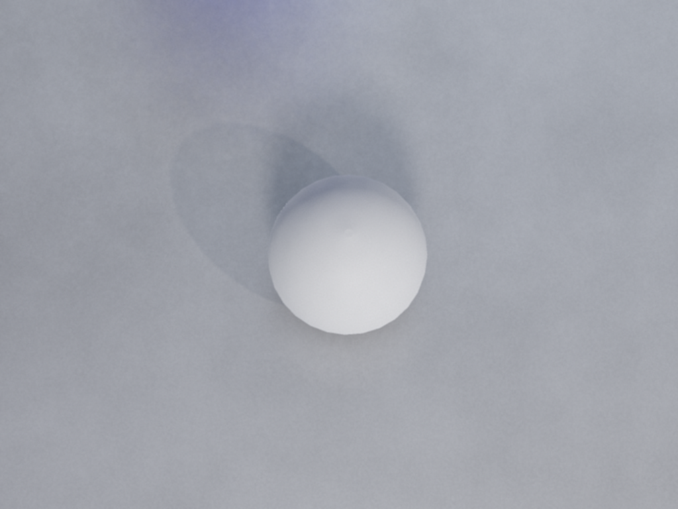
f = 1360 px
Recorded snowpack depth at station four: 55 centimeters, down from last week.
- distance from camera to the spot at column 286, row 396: 37.9 centimeters
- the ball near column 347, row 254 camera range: 34.6 centimeters
